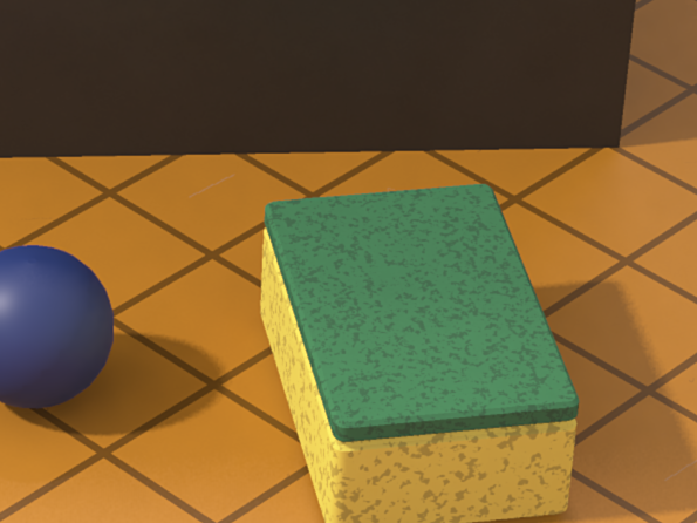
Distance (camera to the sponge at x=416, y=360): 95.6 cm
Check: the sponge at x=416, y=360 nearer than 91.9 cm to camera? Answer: No
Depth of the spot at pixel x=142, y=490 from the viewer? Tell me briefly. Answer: 97 cm.
